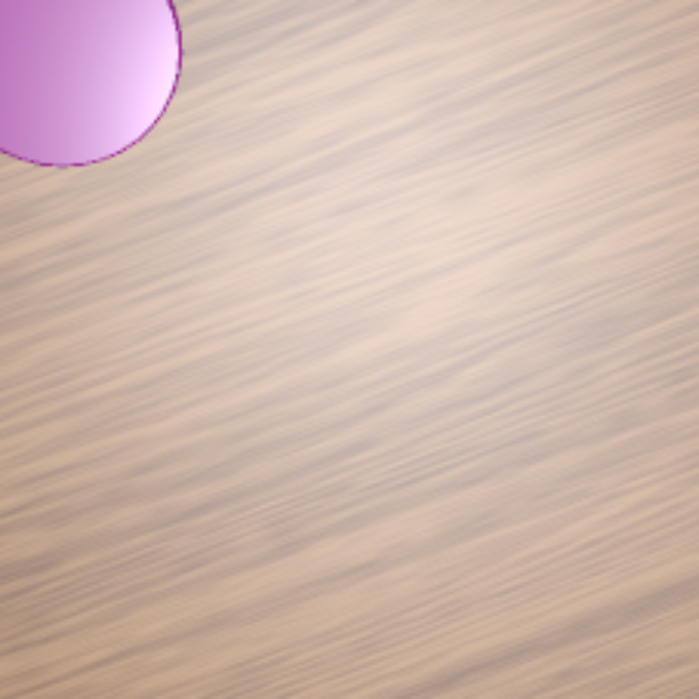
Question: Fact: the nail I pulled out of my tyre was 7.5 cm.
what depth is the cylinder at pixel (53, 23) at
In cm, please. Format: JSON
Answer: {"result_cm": 17.6}

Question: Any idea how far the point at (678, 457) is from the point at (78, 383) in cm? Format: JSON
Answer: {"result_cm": 11.5}

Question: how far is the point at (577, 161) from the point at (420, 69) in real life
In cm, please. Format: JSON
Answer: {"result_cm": 3.2}

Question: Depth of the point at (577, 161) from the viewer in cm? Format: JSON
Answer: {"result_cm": 23.2}

